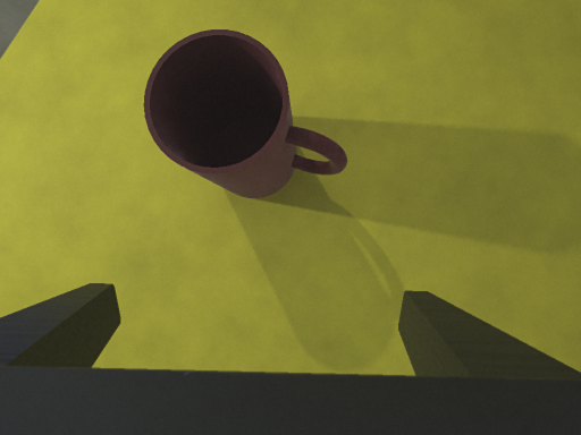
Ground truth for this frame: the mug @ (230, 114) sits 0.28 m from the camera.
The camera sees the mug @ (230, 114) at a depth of 0.28 m.
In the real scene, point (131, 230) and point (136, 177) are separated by 0.052 m, point to point.
